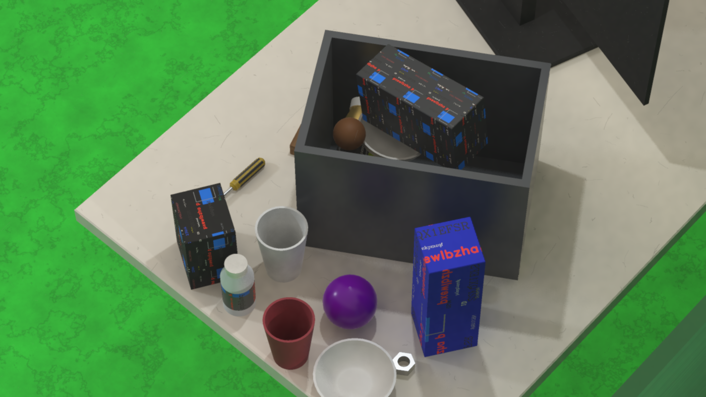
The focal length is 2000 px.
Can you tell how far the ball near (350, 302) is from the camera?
About 2.58m.

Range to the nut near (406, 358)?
About 2.6m.

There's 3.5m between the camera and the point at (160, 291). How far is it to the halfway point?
1.75m.

